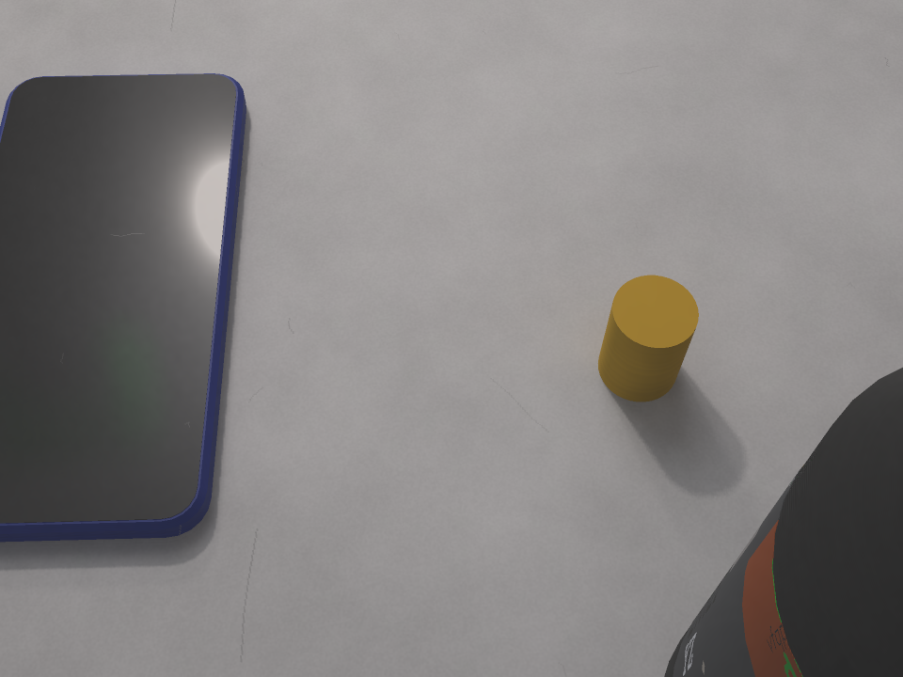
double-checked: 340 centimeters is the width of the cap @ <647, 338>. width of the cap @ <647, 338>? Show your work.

340 centimeters can't be right, so I'll go by the picture.
Distance from the camera ≈ 25.3 cm
Edges: (606, 328), (687, 348)
Size in pixels = √((687 − 606)² + (348 − 328)²) = 83 px
Focal length ≈ 1070 px
Actual size = distance from the camera × size in pixels ÷ focal length = 25.3 × 83 ÷ 1070 = 2.0 cm
